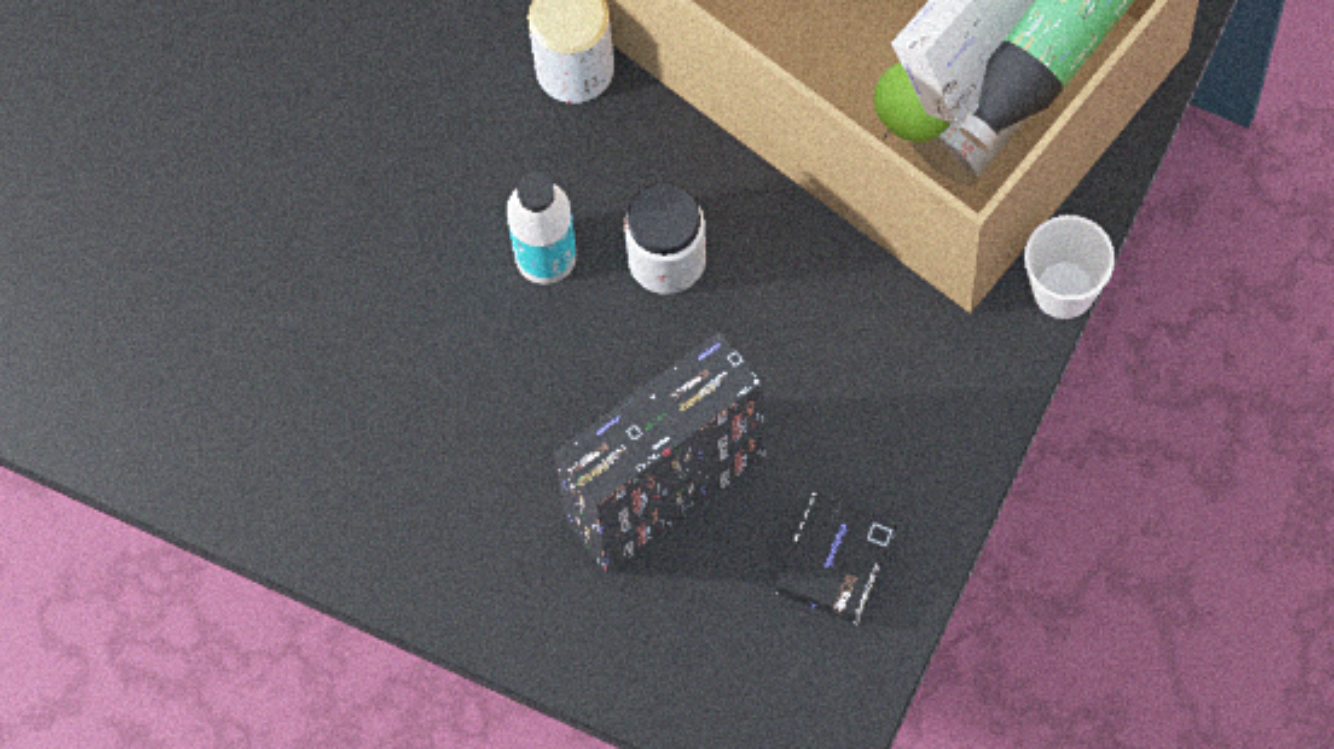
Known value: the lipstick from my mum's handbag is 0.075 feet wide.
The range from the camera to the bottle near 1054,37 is 12.1 feet.
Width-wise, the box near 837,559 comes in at 0.2 feet.
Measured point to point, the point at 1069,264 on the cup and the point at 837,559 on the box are 1.1 feet apart.
